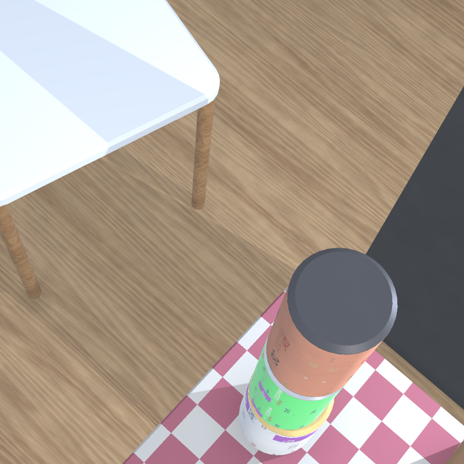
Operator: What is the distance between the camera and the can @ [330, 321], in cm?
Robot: 48.7 centimetres from the camera.
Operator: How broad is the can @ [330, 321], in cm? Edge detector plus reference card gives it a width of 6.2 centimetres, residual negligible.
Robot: The stated value is 6.2 centimetres.
